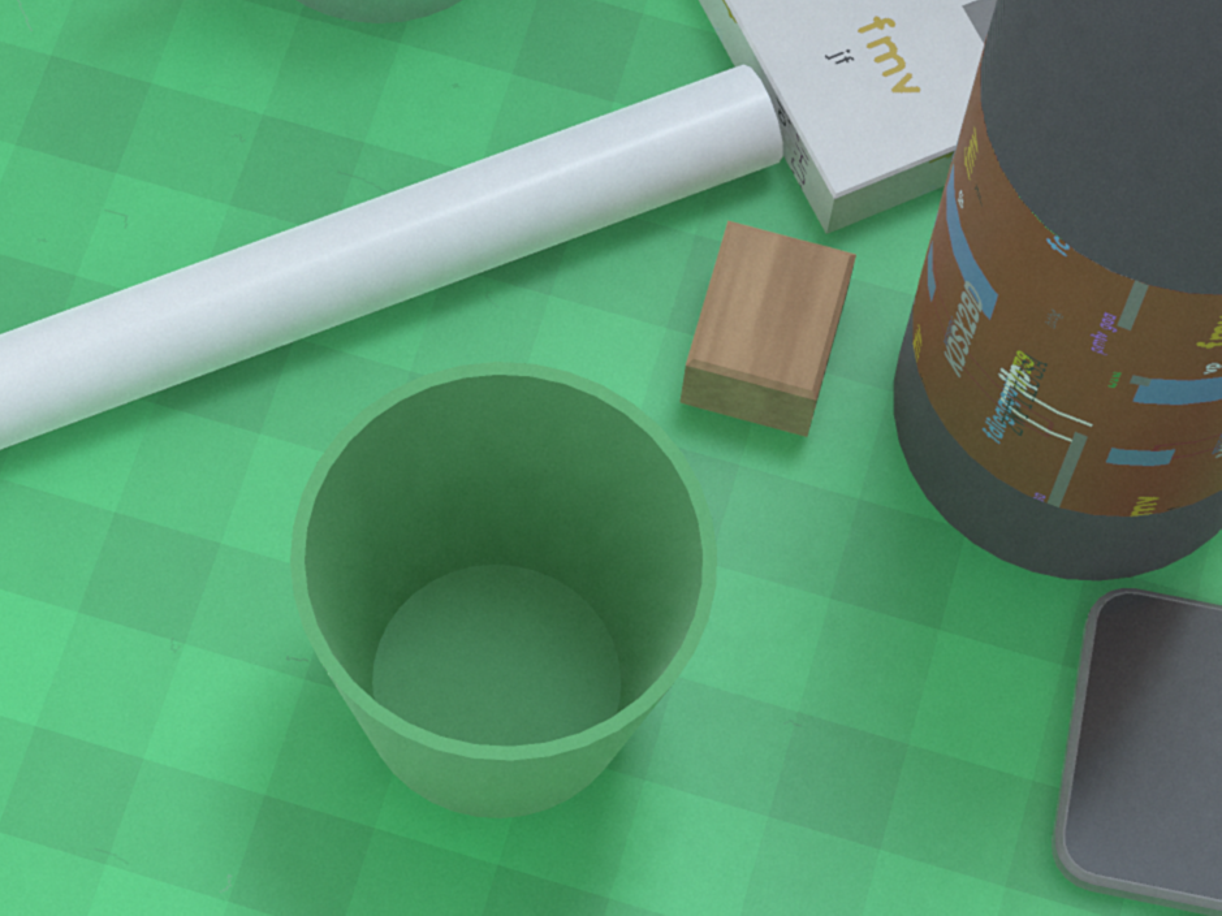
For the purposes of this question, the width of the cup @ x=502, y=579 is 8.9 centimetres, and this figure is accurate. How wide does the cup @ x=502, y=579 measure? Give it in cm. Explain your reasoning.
Actual span: about 8.9 cm (as stated)
No estimate is needed, so the answer is 8.9 cm.
